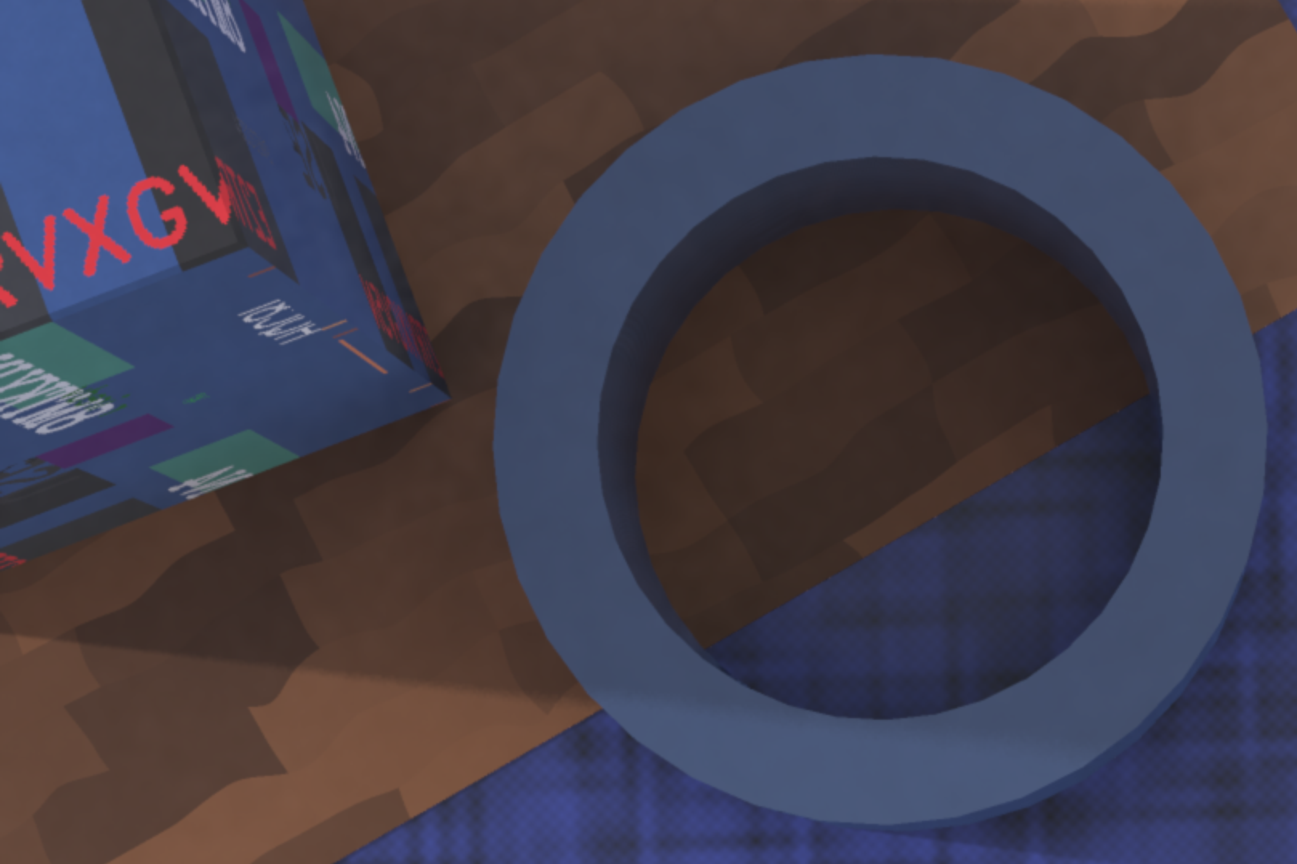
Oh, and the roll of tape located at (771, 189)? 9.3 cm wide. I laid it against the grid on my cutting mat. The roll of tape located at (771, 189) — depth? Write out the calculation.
Physical size = 9.3 cm (from the question)
Opposite edges: (507, 347), (1252, 533)
Size in pixels = sqrt((1252 - 507)^2 + (533 - 347)^2) = 768 px
Focal length: about 4800 px
Distance from the camera = focal length * physical size / size in pixels = 4800 * 9.3 / 768 = 58.1 cm
